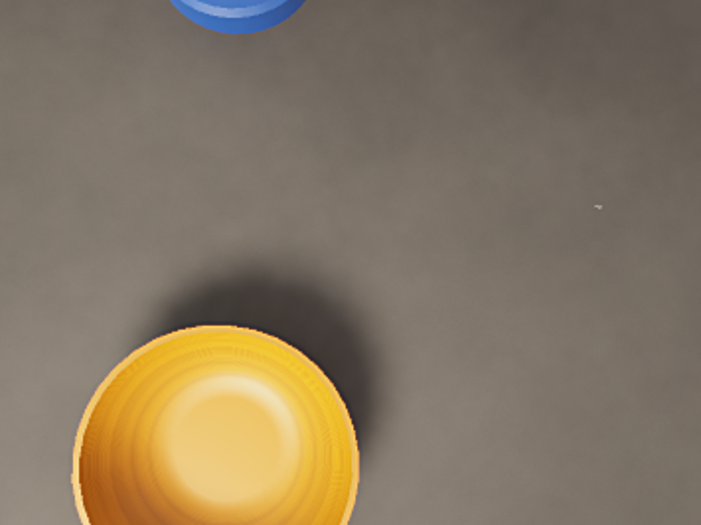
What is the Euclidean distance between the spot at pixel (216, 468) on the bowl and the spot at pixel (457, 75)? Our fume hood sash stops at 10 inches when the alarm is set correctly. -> About 9.5 inches.
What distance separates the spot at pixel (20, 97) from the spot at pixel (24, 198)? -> About 2.1 inches.
